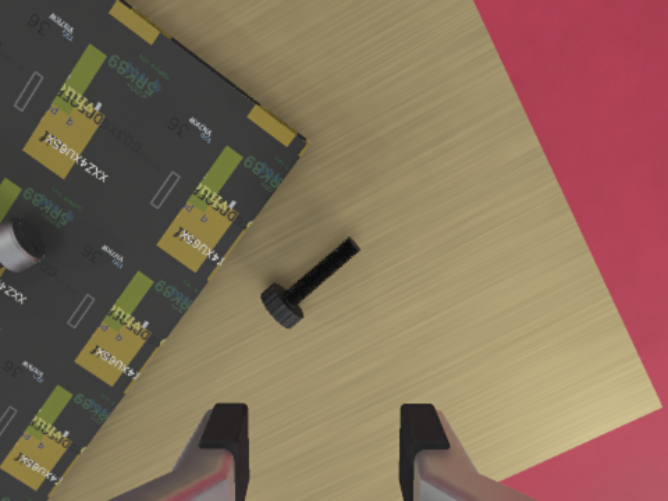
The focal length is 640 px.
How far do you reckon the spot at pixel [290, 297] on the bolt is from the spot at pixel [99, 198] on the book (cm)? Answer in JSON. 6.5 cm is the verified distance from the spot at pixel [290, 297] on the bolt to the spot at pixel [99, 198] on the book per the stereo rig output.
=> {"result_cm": 6.5}
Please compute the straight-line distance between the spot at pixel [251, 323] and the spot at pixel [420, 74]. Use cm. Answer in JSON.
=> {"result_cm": 9.7}
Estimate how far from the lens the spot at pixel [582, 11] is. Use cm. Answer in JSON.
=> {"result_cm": 19.2}
